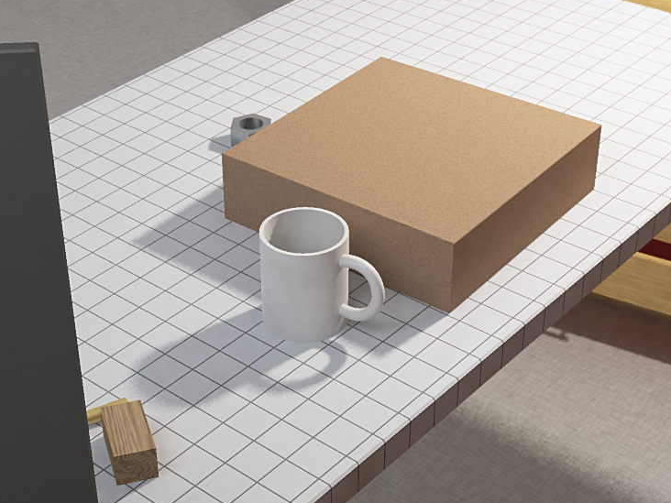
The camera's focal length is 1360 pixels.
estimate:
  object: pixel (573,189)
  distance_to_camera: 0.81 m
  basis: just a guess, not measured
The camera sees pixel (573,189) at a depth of 1.23 m.
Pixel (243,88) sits 1.45 m from the camera.
